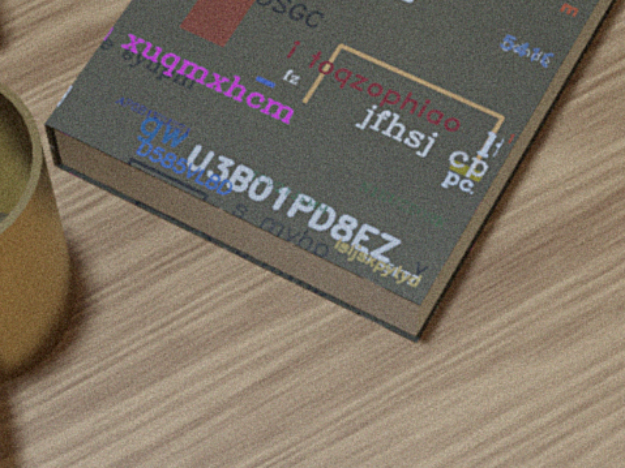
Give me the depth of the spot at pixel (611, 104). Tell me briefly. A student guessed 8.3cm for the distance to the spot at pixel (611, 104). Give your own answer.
77.1cm or so.
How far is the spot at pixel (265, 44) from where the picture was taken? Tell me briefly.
Depth: 74.8cm.
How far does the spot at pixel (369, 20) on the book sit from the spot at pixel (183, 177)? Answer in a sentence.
They're about 9.4cm apart.
